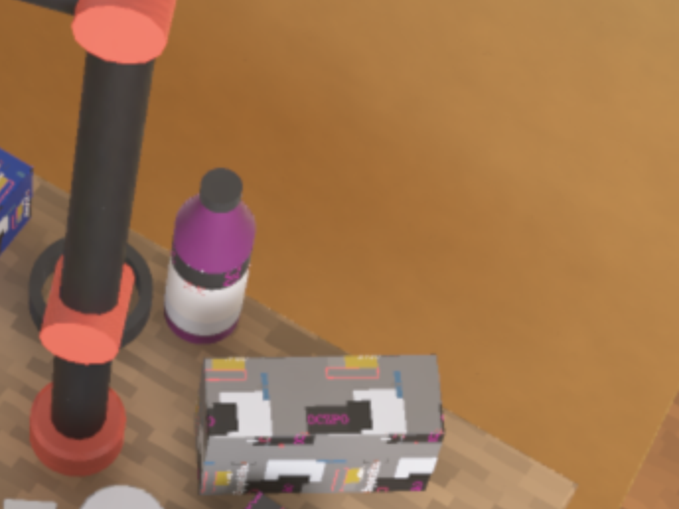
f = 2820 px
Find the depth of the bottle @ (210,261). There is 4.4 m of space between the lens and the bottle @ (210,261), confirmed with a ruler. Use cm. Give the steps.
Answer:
Distance = 440.0 cm (from the question)
No estimate is needed, so the answer is 440.0 cm.
